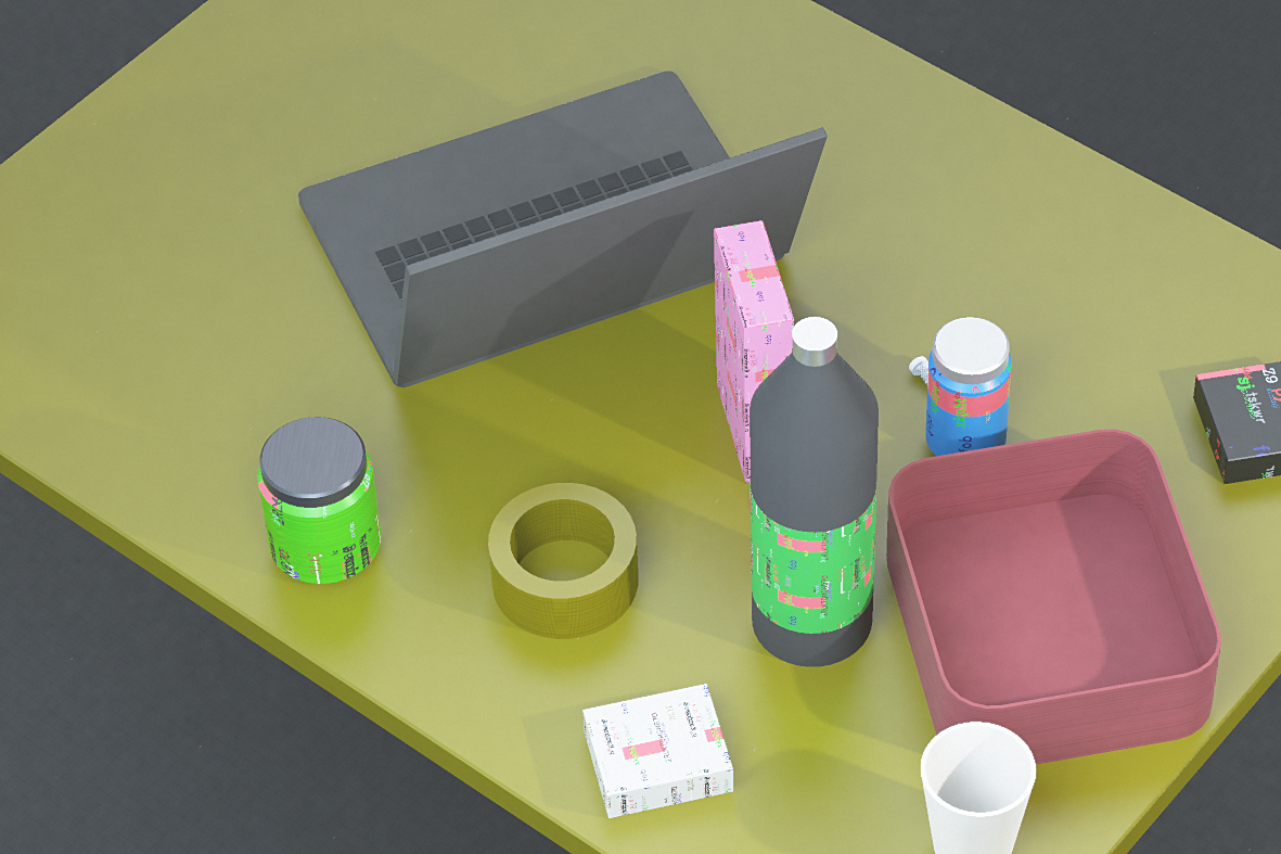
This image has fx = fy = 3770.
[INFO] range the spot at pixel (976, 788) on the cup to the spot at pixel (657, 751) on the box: 0.7 feet
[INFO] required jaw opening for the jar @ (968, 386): 0.2 feet
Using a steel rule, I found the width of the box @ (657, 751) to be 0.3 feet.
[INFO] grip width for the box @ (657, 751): 0.3 feet
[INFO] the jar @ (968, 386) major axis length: 0.3 feet
